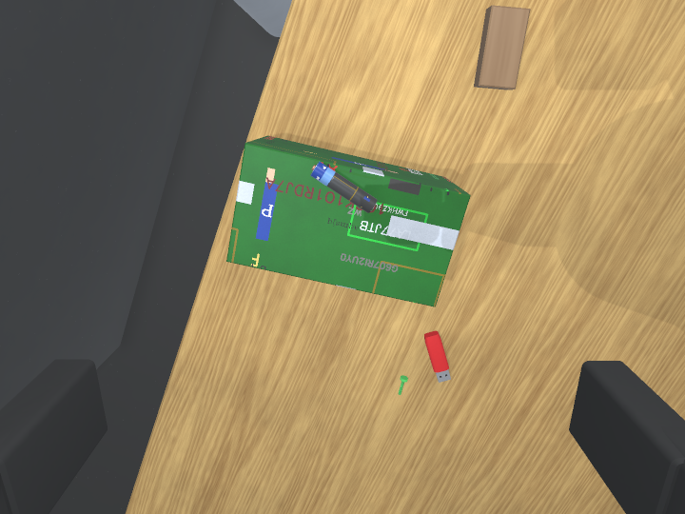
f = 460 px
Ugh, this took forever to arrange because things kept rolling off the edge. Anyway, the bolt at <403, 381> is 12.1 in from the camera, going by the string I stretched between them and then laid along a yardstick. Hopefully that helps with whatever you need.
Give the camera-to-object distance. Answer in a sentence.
The camera is separated from the bolt at <403, 381> by 12.1 in.
